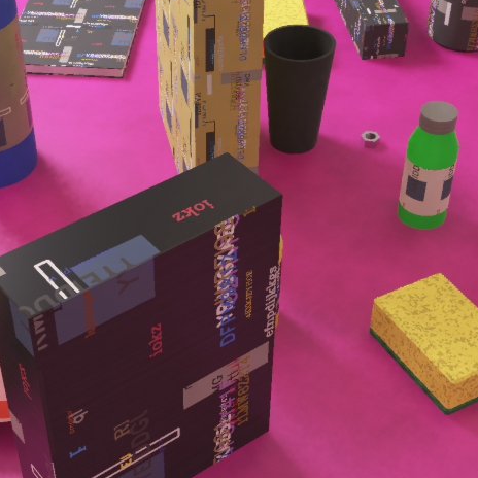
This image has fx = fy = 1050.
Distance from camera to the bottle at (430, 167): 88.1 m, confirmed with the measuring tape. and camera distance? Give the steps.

88.1 m can't be right, so I'll go by the picture.
Actual size: about 4.1 cm
Edges: (405, 160), (454, 169)
Apparent size = sqrt((454 - 405)^2 + (169 - 160)^2) = 50 px
Distance from the camera = focal length * actual size / apparent size = 1050 * 4.1 / 50 = 86.1 cm
